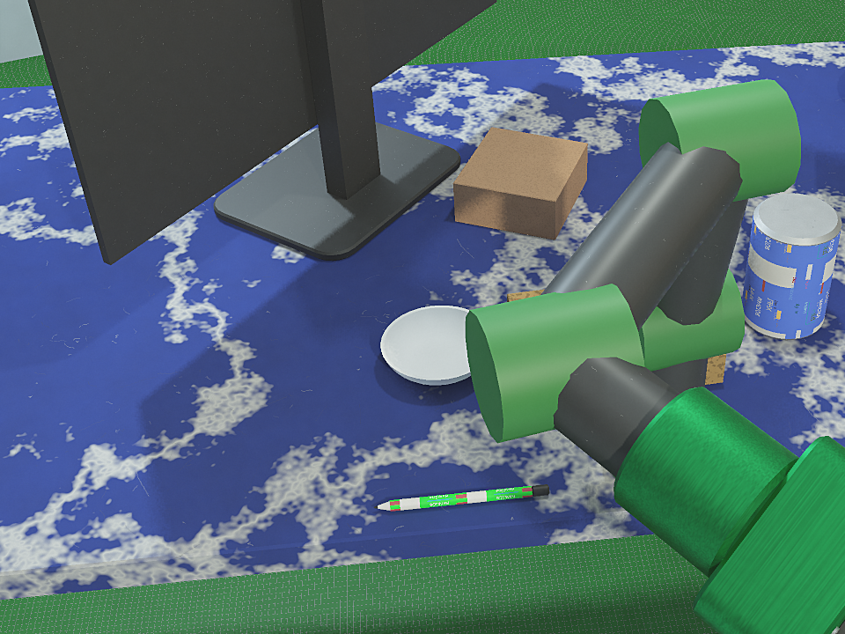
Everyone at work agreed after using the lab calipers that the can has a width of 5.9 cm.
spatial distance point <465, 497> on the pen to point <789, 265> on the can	27.5 cm
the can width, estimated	5.9 cm
